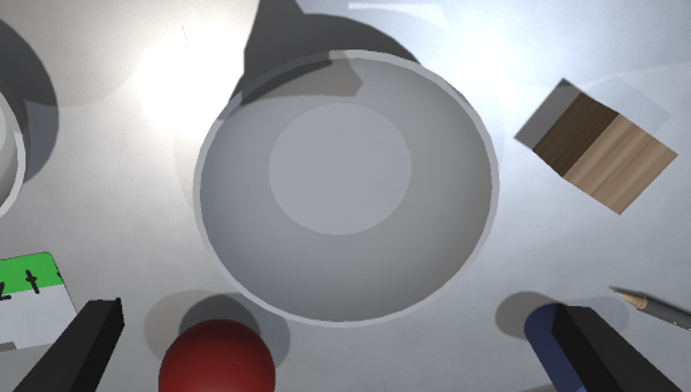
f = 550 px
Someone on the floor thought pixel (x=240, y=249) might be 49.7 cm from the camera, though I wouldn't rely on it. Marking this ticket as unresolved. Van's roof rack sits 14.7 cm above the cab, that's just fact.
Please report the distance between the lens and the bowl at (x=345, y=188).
25.6 cm

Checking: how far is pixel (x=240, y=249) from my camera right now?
24.2 cm

